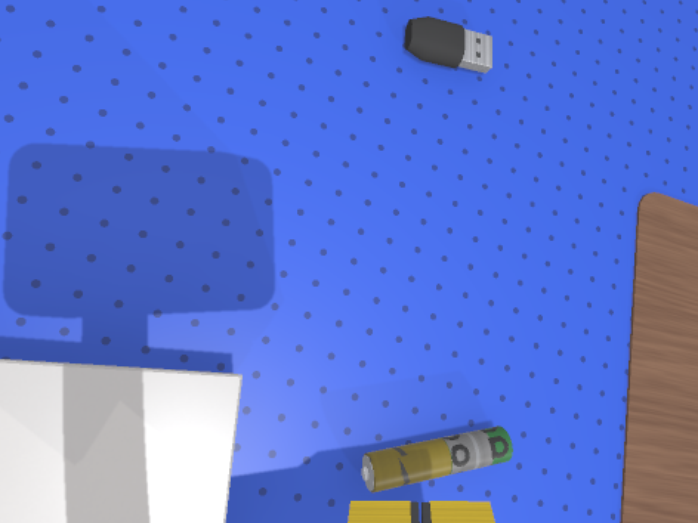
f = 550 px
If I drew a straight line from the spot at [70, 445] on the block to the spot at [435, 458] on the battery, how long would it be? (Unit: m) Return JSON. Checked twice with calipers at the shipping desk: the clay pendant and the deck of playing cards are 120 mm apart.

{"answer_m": 0.09}

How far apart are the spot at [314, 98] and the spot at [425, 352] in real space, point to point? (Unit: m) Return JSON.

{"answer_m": 0.086}

